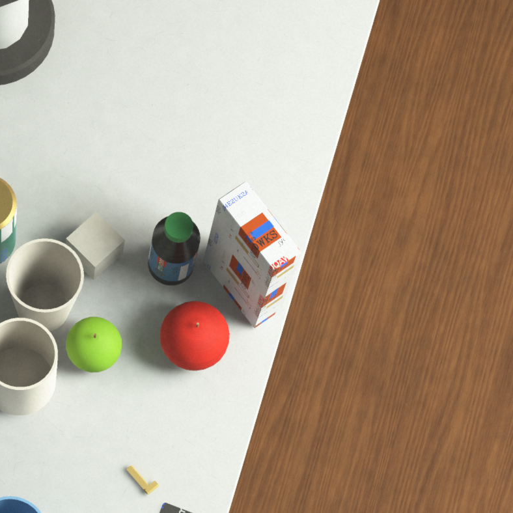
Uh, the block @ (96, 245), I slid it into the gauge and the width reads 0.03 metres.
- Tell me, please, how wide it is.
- 0.03 metres.
